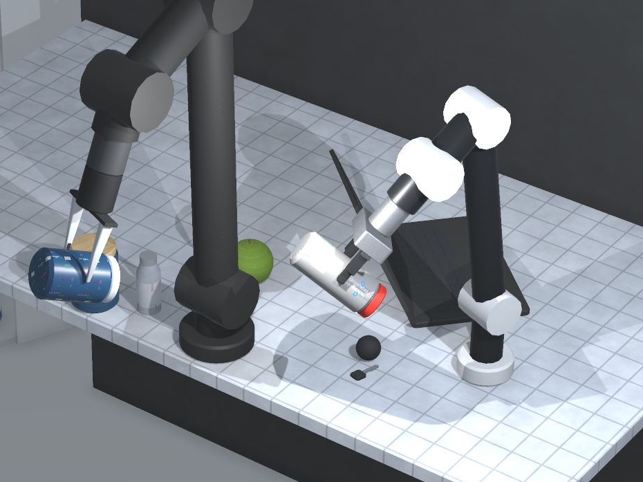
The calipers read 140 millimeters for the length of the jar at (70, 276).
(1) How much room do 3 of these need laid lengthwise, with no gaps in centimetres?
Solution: 42 cm.
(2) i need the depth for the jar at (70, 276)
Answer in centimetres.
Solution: 400 cm.
